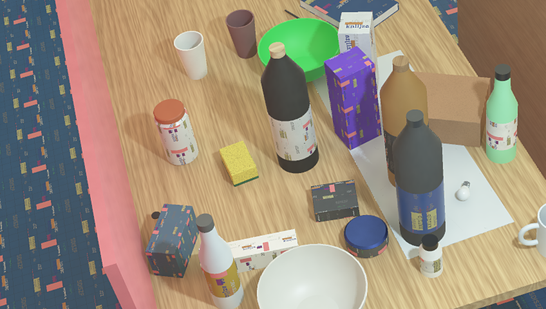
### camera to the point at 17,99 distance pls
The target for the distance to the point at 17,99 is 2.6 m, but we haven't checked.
3.51 m

